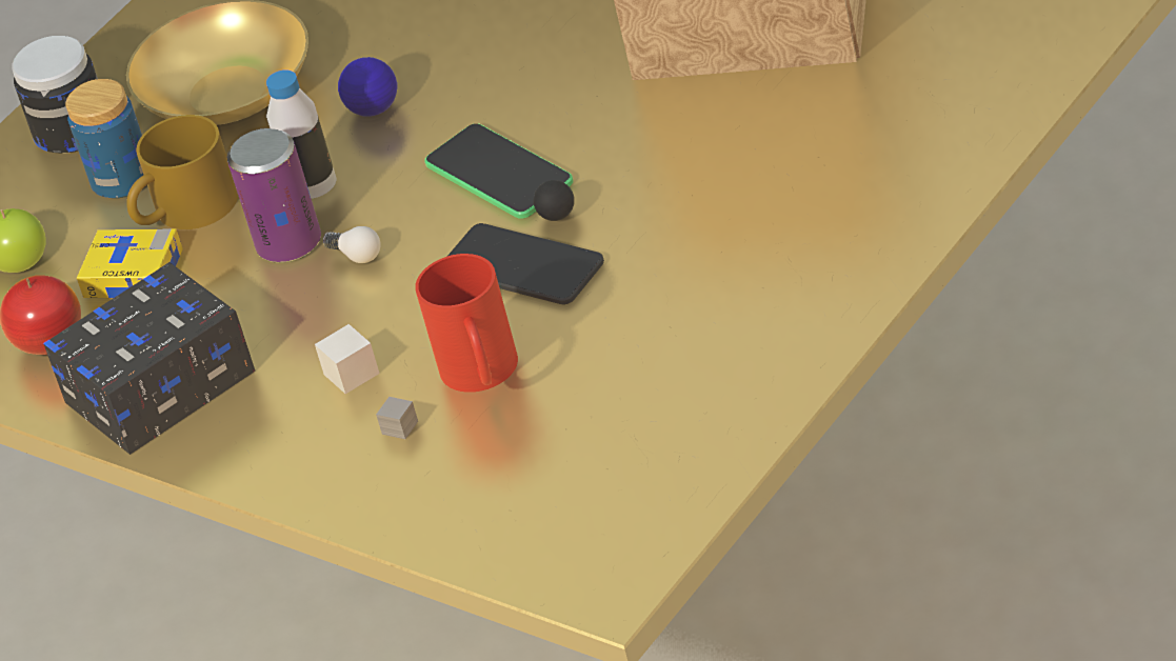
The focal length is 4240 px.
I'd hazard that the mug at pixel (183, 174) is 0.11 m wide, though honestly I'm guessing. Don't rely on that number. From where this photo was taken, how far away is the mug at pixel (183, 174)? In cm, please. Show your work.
Physical size ≈ 9.7 cm
Edge pixels: (131, 188), (226, 161)
Apparent size = √((226 - 131)² + (188 - 161)²) = 99 px
Distance from the camera = focal length · physical size / apparent size = 4240 · 9.7 / 99 = 415.4 cm
